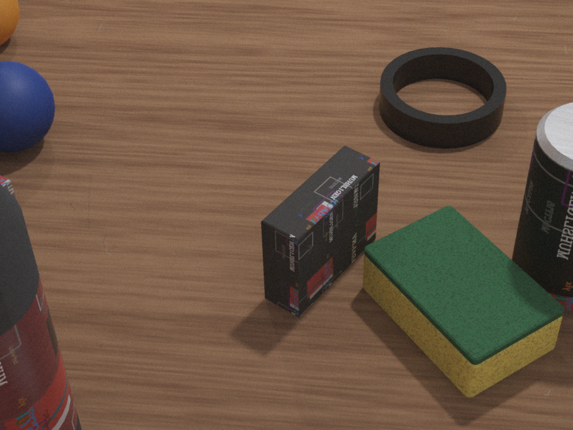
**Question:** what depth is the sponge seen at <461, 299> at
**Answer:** ~61.6 cm

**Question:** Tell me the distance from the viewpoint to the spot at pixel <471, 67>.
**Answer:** ~81.3 cm

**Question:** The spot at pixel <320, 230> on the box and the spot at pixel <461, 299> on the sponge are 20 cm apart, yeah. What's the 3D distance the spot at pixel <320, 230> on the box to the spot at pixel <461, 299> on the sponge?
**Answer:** 20 cm

